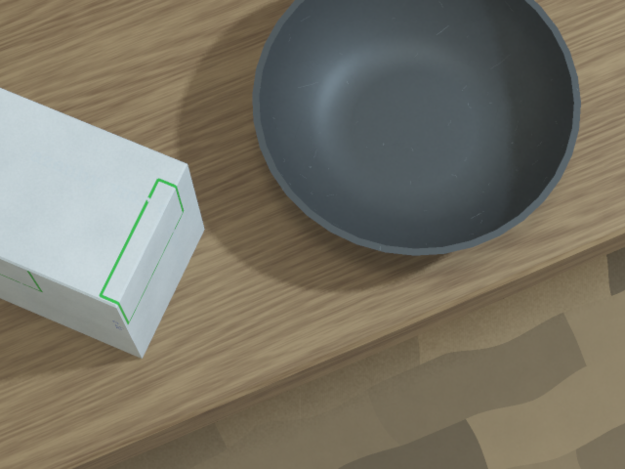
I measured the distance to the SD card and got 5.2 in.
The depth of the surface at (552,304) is 56.8 in.
